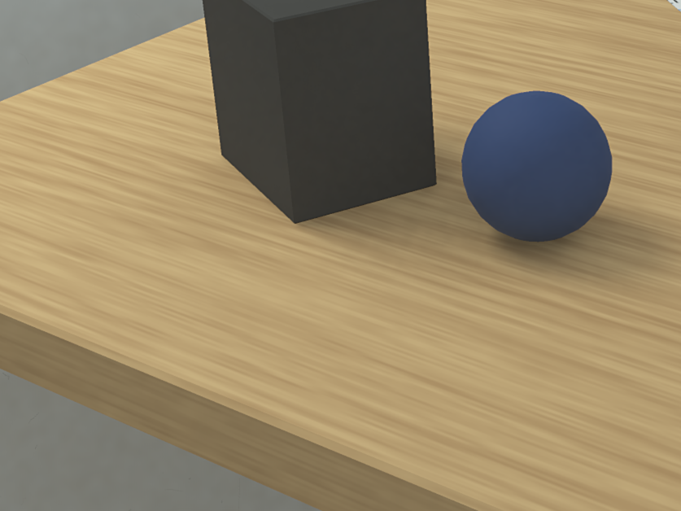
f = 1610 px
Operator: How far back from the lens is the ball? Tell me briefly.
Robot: 57.7 centimetres, roughly.
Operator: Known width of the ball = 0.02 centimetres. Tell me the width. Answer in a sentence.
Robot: That 0.02 centimetres doesn't fit this picture. I'd estimate 5.5 centimetres.
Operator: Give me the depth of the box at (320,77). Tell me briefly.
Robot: Approximately 61.2 centimetres.
